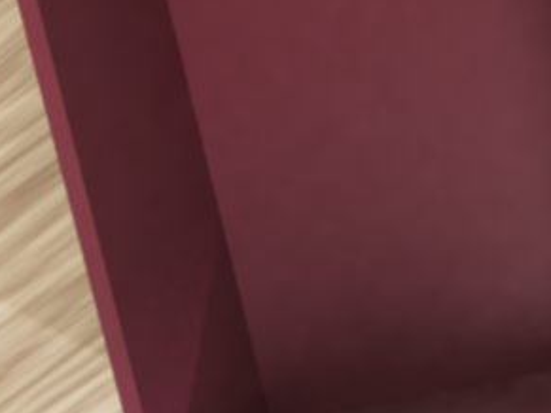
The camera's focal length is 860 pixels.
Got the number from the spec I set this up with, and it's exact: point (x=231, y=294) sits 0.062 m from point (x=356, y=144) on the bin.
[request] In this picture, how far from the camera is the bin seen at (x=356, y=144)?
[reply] 0.272 m.
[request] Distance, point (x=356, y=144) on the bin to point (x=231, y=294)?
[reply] 0.062 m.
